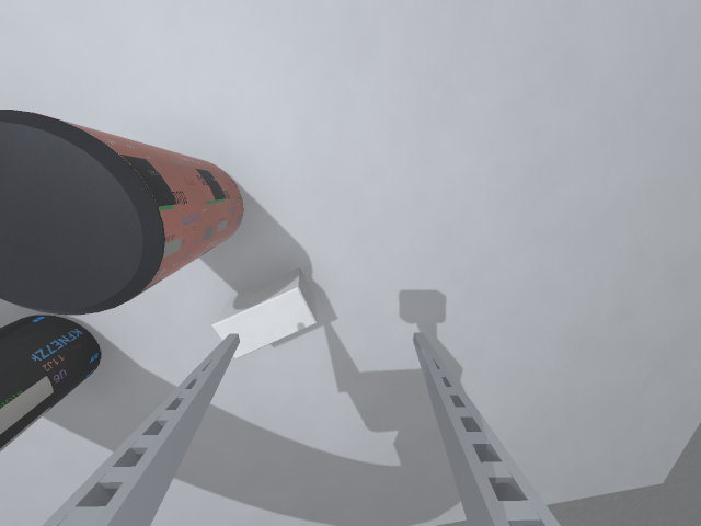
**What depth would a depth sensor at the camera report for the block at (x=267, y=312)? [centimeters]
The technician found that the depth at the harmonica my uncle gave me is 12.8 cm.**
~17.4 cm

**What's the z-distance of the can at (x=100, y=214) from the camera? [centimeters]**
~7.7 cm

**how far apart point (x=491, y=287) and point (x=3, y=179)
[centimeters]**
~32 cm

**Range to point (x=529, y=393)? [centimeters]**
~32 cm

